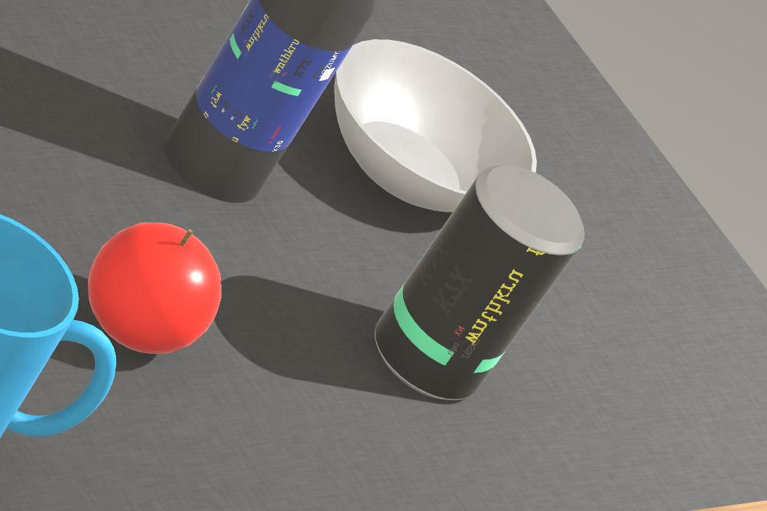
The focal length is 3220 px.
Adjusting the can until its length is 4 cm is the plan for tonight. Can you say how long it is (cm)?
The true length of the can, not its pixel size, is 13 cm.
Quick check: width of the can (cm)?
For the can, the width is 6 cm.
